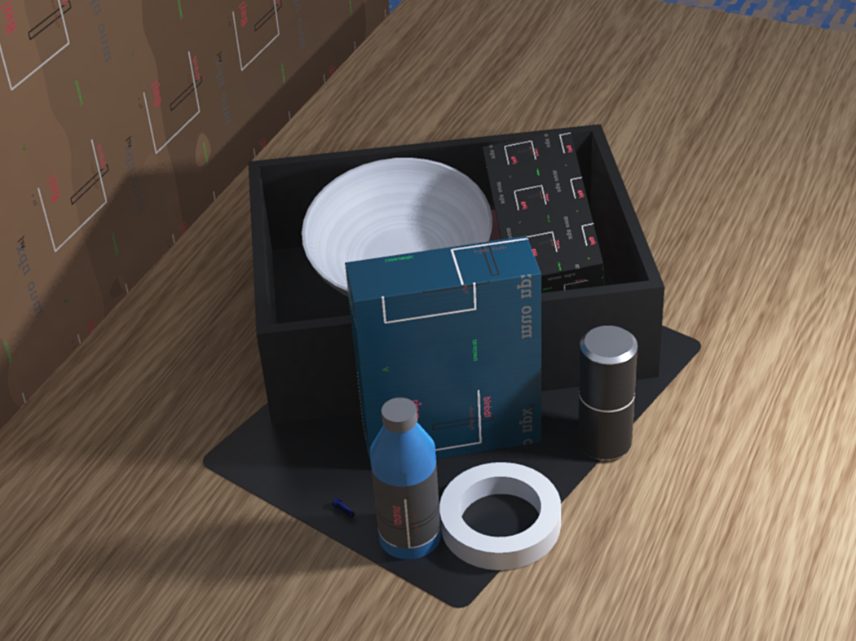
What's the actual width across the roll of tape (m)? I'd estimate 0.11 metres.
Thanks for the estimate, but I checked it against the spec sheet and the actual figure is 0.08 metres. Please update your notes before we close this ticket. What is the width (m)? From what you told me, 0.08 metres.
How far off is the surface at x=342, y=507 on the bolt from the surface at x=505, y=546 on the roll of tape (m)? 0.12 metres
